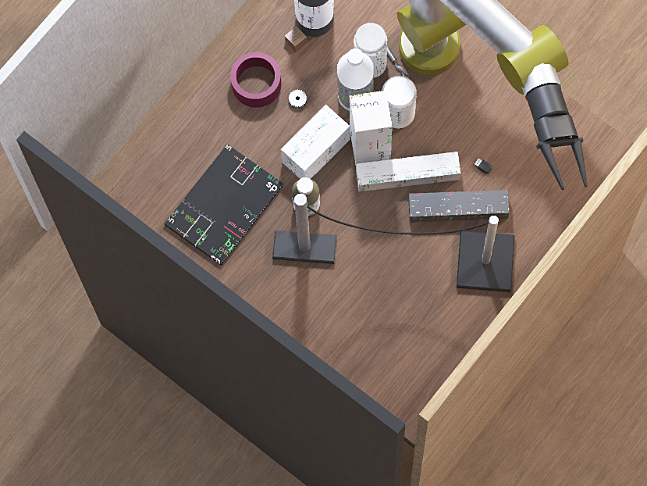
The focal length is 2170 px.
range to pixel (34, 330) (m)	4.82
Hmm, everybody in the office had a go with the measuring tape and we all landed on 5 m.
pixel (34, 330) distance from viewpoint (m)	5
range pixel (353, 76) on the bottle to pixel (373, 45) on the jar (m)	0.09
